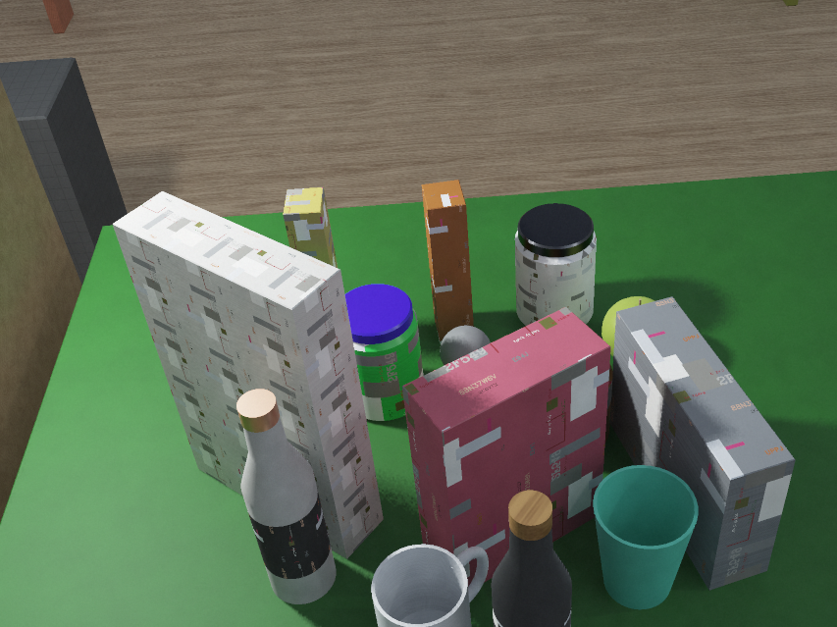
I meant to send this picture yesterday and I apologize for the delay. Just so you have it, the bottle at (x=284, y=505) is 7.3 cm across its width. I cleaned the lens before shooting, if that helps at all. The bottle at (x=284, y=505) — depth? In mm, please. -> 1047mm.
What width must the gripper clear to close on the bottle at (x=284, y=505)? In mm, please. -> 73mm.
